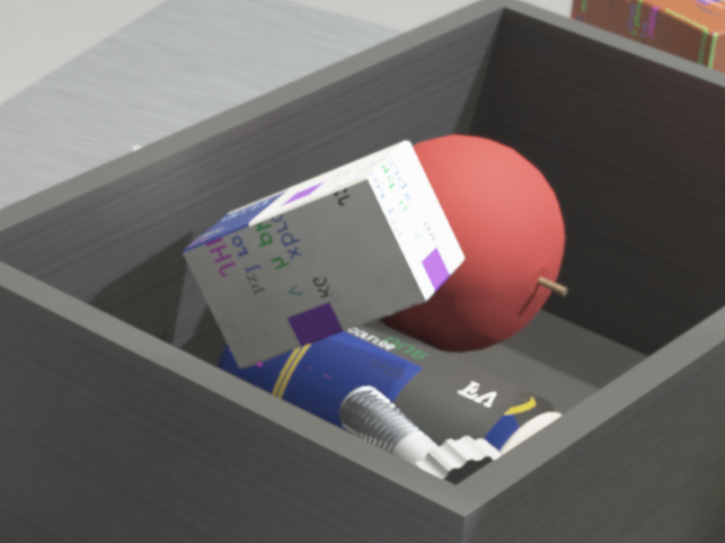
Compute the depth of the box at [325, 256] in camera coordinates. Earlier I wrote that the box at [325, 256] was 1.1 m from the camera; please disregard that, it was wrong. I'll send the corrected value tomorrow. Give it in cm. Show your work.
Real size ≈ 7.9 cm
Endpoints: (209, 305), (441, 210)
Size in the image = √((441 − 209)² + (305 − 210)²) = 251 px
Focal length ≈ 2510 px
Depth = focal length × real size / size in the image = 2510 × 7.9 / 251 = 79.0 cm
